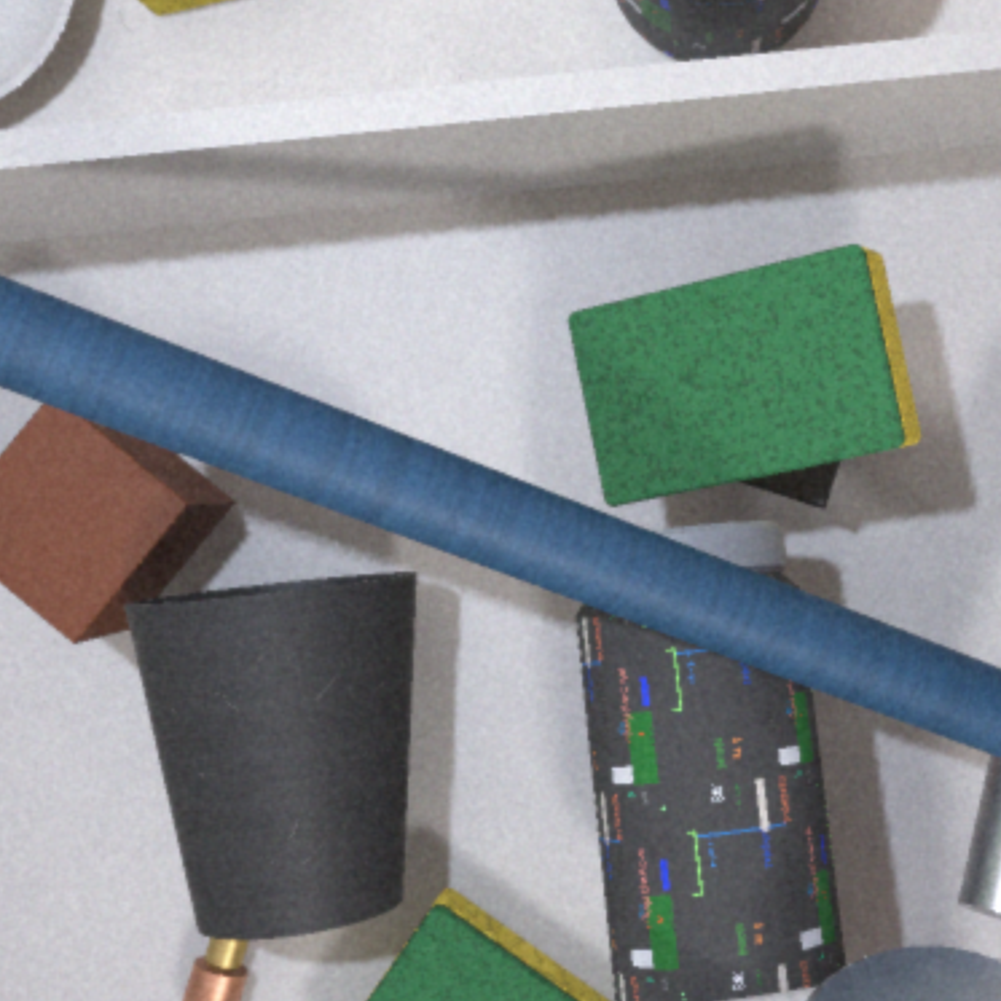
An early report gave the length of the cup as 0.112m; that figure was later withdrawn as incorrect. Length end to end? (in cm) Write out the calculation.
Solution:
Depth: about 50.7 cm
Edge pixels: (269, 583), (312, 932)
Size in the image = sqrt((312 - 269)^2 + (932 - 583)^2) = 352 px
Focal length: about 1740 px
Physical size = depth * size in the image / focal length = 50.7 * 352 / 1740 = 10.3 cm
